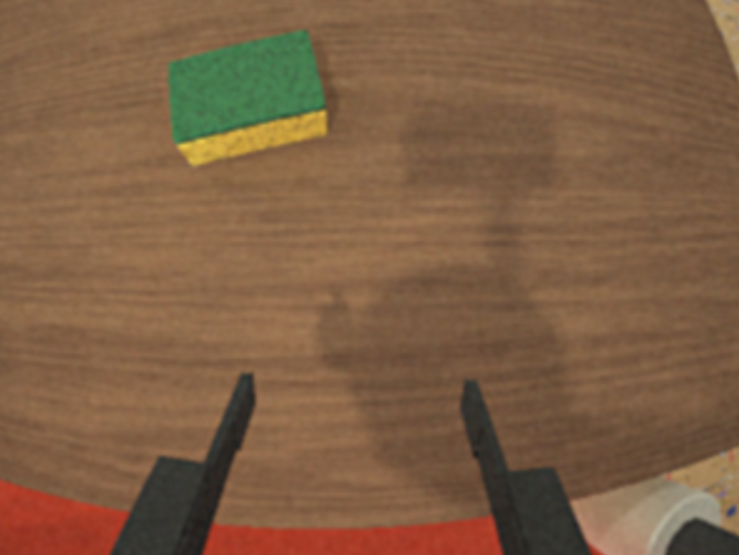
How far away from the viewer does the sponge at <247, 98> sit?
24.4 cm.

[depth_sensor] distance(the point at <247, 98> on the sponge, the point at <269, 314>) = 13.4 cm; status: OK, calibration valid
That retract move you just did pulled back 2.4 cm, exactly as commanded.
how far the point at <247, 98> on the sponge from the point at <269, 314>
13.4 cm.

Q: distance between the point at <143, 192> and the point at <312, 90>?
13.6 cm.

